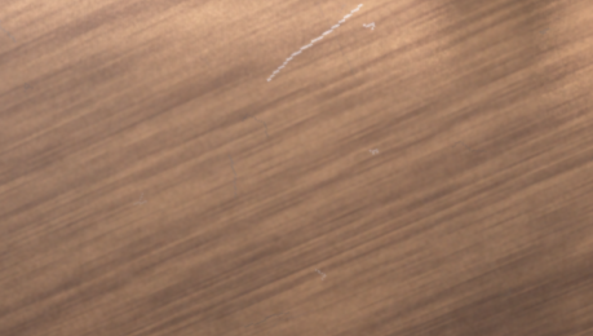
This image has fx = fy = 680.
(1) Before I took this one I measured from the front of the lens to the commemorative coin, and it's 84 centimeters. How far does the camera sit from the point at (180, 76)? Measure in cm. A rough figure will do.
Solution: 10 centimeters.
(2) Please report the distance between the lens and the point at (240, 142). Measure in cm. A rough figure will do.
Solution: 11 centimeters.
